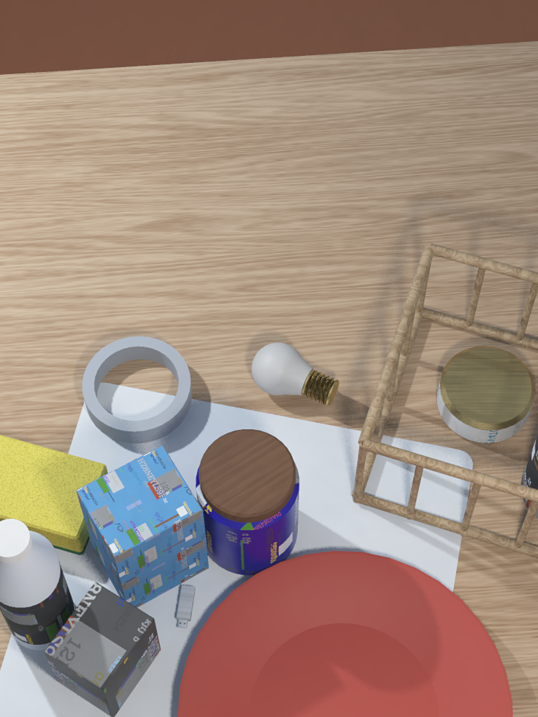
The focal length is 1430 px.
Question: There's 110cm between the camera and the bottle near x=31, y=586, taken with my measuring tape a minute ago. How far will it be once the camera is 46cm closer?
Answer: 64cm

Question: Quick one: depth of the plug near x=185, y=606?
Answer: 122.6cm

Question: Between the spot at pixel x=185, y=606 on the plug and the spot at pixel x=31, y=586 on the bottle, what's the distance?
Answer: 17.2cm

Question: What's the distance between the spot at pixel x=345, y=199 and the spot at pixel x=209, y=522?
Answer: 42.1cm

